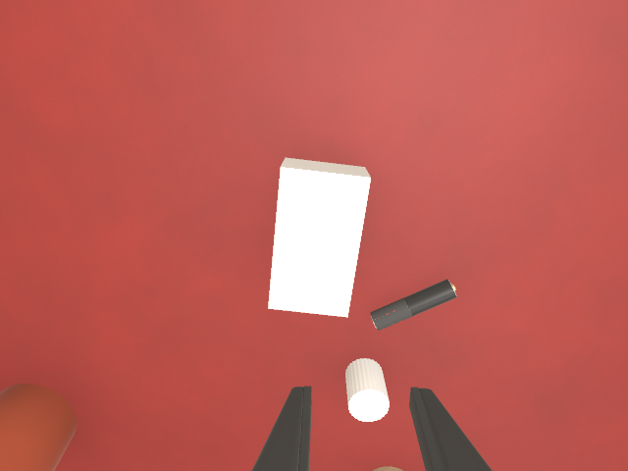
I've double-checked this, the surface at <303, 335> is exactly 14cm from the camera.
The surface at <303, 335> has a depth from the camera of 14cm.
